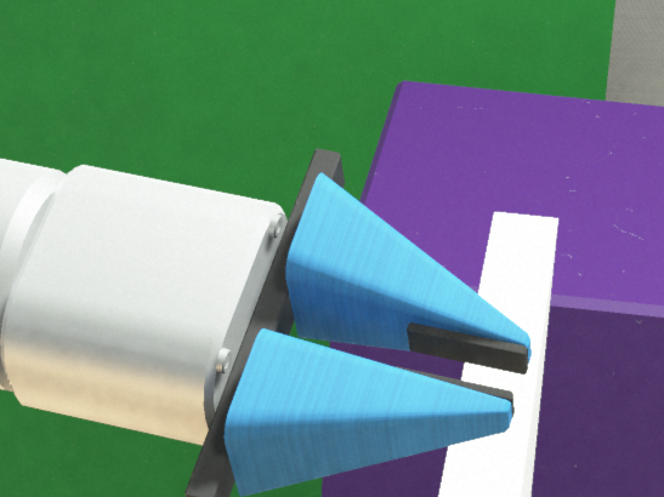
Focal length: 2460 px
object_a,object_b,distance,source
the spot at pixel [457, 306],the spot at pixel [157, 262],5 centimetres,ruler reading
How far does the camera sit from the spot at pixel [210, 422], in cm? 40.4
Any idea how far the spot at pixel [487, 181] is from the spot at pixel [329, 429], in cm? 61
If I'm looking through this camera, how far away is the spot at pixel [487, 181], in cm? 99.9
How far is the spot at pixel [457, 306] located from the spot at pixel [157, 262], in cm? 5
